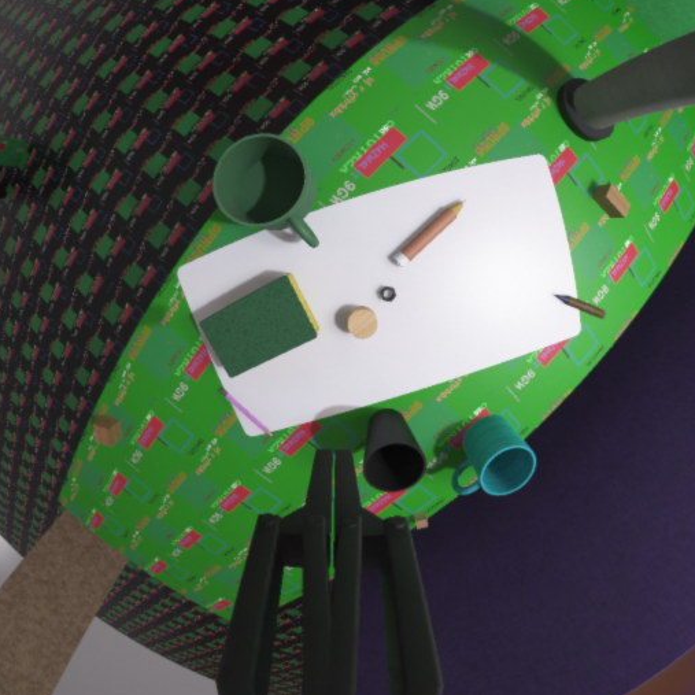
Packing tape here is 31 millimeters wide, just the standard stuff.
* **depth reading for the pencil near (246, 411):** 428 millimeters
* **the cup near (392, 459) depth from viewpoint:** 405 millimeters
